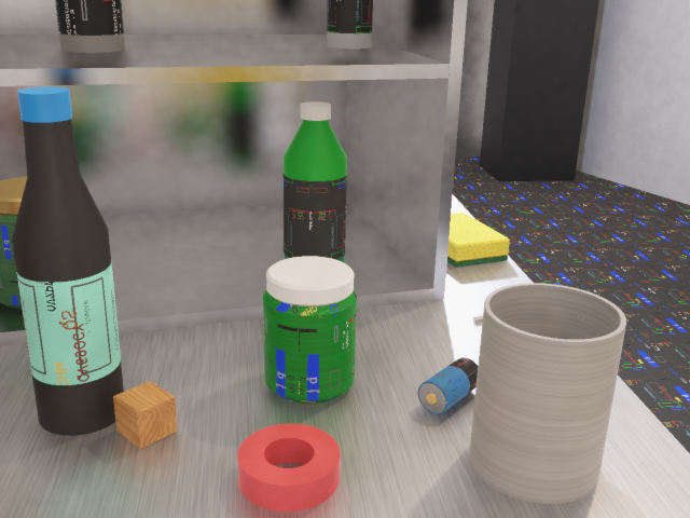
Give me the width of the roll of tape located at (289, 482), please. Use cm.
6.1
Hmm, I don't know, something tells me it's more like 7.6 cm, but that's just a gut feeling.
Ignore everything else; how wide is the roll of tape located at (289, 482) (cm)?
6.1
